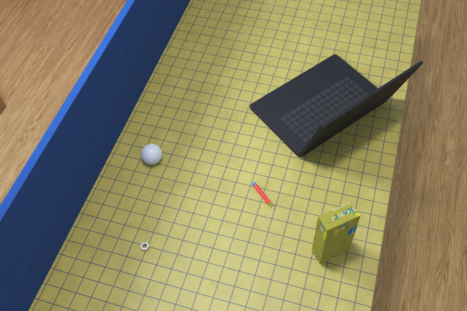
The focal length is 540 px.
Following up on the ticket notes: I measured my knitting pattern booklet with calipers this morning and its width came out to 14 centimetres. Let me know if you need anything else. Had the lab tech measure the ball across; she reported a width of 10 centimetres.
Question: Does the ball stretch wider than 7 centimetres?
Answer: yes

